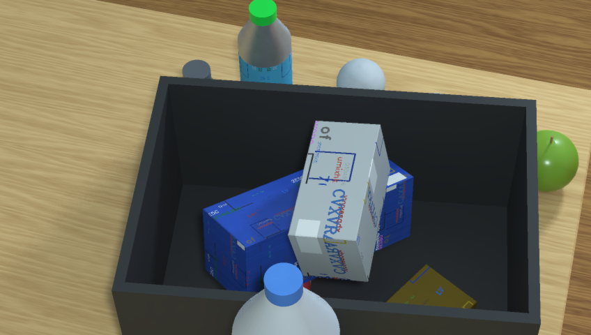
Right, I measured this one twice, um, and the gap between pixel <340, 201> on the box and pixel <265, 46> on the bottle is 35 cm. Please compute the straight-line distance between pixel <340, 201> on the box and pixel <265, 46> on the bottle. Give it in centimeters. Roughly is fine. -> I get 35 cm.
